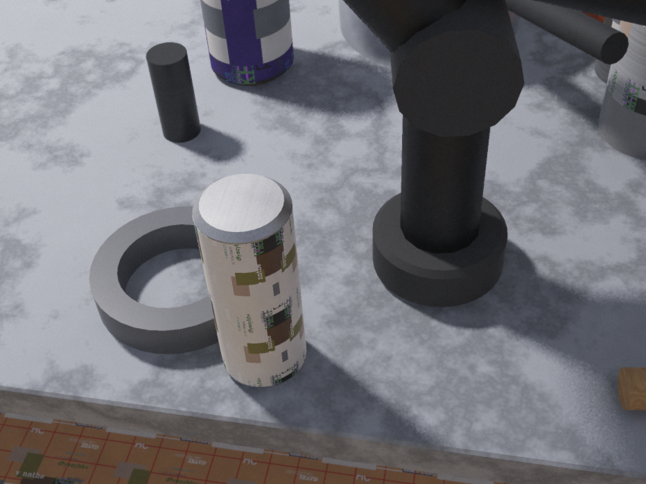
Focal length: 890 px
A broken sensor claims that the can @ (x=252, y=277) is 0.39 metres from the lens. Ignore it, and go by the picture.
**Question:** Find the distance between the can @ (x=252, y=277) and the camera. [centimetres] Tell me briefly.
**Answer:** Its depth is about 46.9 cm.

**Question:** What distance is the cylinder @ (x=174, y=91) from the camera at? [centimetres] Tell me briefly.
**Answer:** It's 68.2 cm away.

